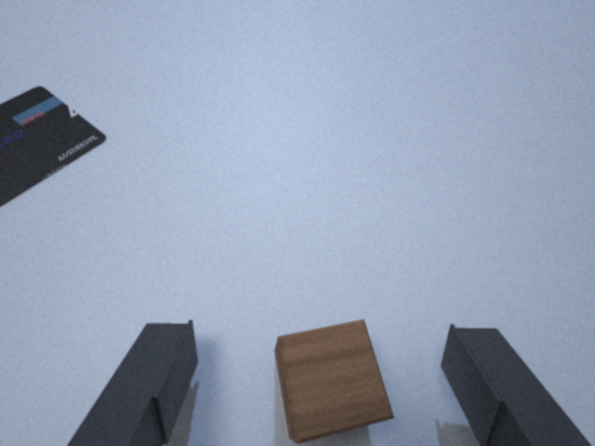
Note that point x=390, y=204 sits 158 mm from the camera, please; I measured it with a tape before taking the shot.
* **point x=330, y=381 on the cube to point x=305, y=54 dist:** 191 mm.
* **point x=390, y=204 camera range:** 158 mm.
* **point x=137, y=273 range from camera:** 129 mm.
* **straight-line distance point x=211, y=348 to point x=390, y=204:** 100 mm.
